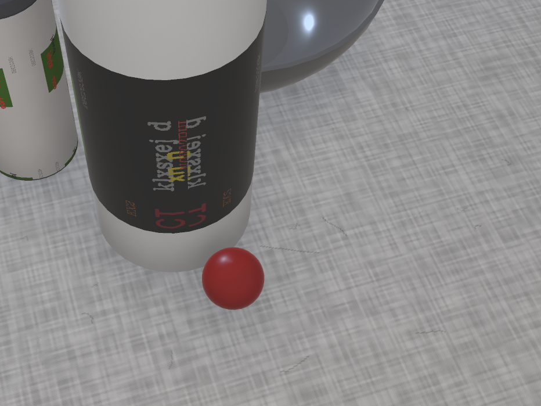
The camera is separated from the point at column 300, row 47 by 22.6 in.
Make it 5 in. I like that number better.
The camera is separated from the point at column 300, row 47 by 22.6 in.
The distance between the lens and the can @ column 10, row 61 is 16.8 in.
